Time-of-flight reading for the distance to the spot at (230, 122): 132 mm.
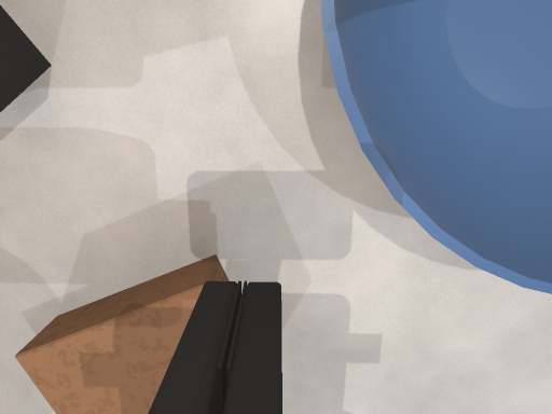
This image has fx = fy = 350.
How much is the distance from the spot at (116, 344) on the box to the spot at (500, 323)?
around 158 mm
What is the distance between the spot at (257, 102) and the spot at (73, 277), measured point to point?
around 107 mm
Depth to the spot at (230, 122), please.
132 mm
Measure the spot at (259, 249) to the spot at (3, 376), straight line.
around 137 mm
